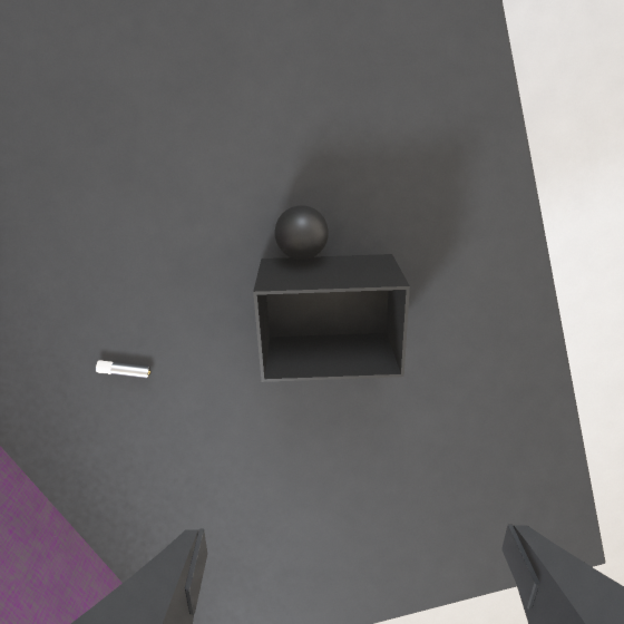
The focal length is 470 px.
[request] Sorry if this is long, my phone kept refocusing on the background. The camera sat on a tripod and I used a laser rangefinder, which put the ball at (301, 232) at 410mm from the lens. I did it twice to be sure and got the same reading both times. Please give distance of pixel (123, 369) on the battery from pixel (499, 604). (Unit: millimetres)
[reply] ~2710mm.
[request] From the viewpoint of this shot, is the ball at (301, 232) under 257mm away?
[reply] No.
